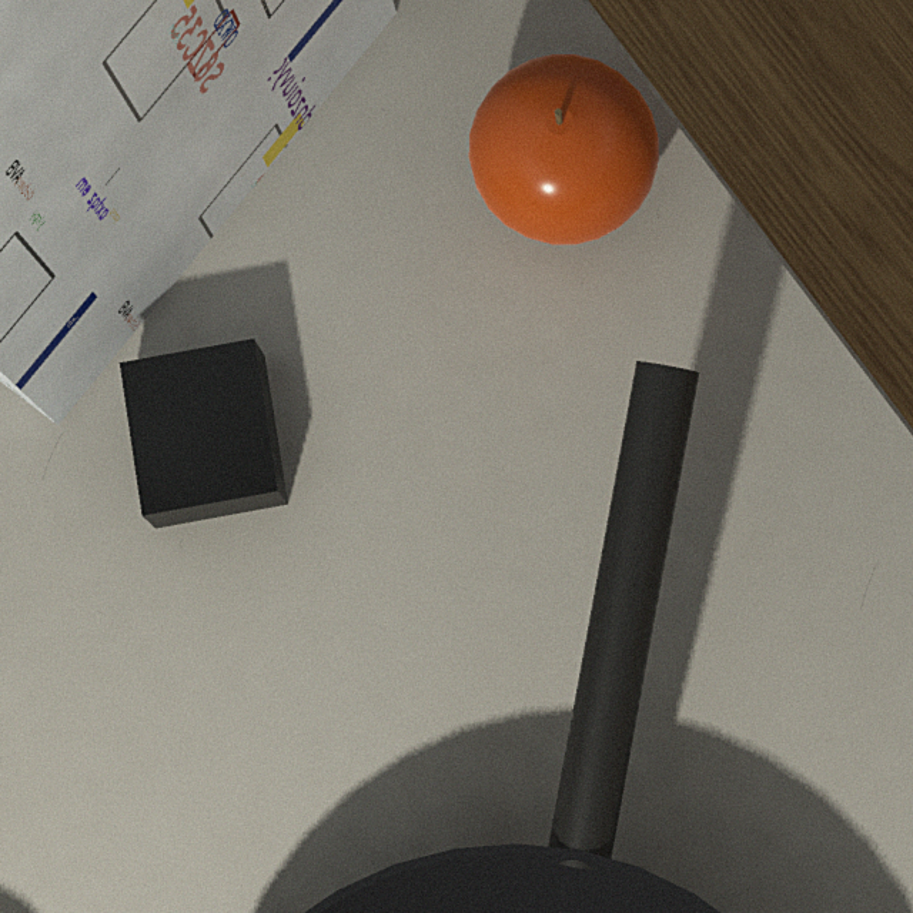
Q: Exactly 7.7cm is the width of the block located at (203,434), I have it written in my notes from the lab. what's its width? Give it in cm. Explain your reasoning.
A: Physical size = 7.7 cm, as given
So the width is 7.7 cm.
